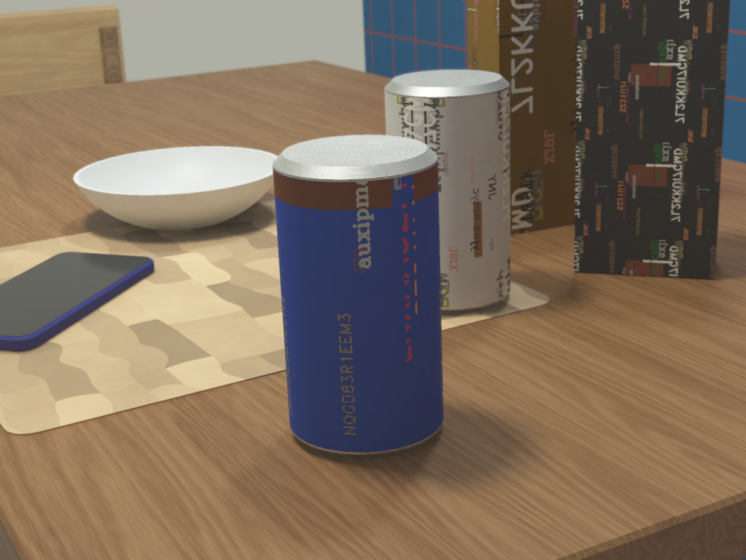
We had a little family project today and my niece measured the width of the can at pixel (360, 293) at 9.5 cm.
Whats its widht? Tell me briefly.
9.5 cm wide.
